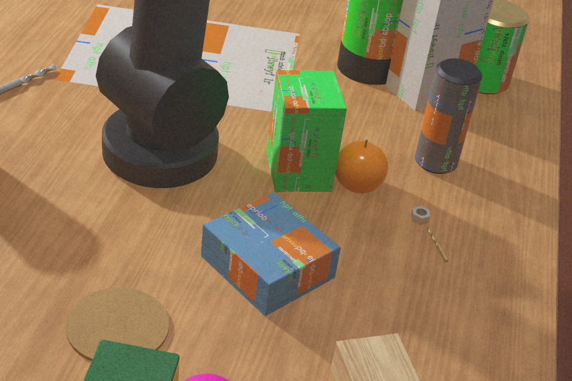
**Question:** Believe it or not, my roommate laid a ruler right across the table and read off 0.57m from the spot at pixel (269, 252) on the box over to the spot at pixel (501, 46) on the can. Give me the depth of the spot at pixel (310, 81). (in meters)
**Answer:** approx. 1.185m

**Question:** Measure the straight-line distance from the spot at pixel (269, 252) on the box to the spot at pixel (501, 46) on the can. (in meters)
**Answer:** 0.57m

